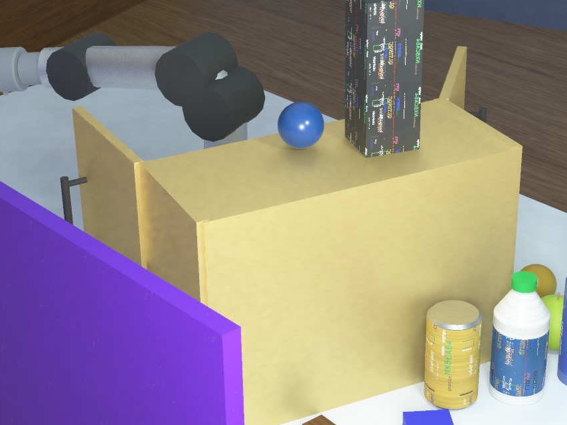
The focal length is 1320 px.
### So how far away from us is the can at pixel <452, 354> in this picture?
5.2 ft.

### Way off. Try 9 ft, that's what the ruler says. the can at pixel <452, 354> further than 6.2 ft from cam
Yes.

